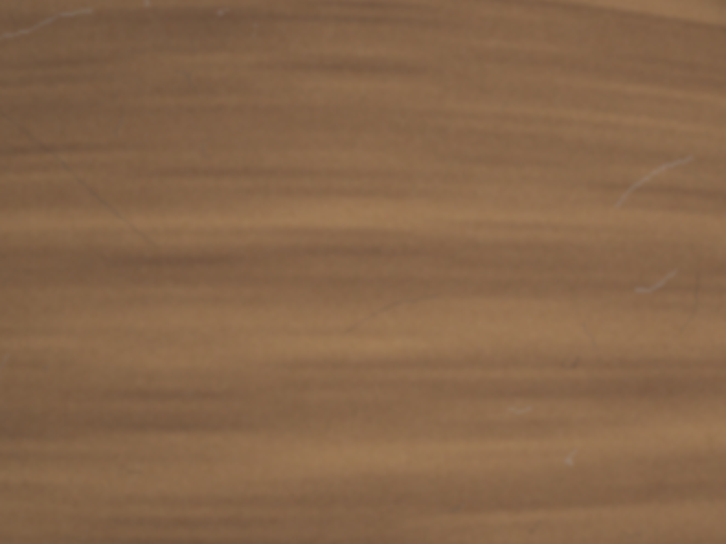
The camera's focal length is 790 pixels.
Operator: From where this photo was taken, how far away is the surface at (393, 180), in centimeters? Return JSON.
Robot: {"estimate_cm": 13.3}
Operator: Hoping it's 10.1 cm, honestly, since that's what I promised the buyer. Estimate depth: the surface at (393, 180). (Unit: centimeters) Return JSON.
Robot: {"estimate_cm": 13.3}
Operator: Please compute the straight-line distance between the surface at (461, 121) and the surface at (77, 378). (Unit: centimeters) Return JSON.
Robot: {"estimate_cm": 7.8}
